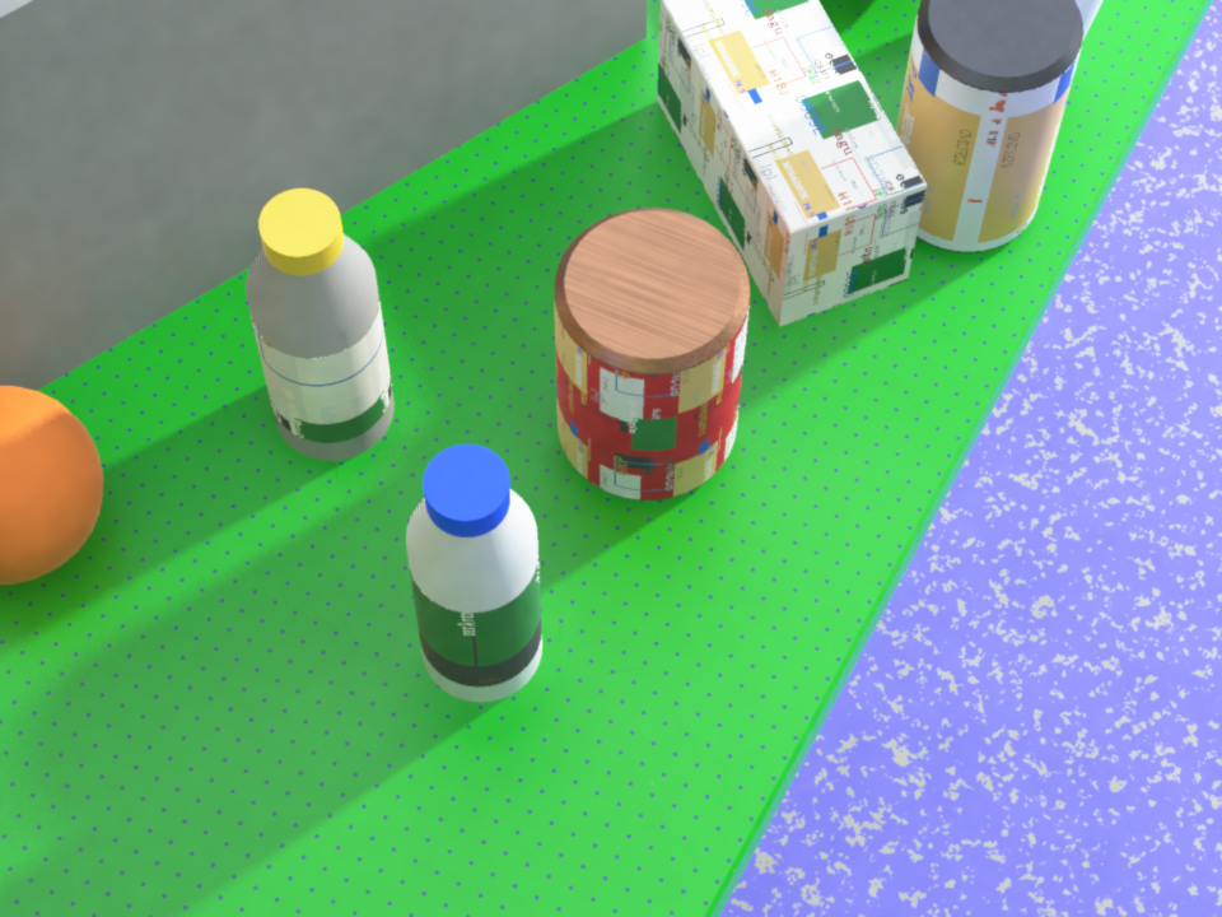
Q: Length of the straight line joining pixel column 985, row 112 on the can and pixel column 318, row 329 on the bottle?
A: 27.6 cm
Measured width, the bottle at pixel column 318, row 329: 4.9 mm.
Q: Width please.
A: That 4.9 mm doesn't fit this picture. I'd estimate 4.9 cm.
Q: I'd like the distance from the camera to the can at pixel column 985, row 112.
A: 98.1 cm
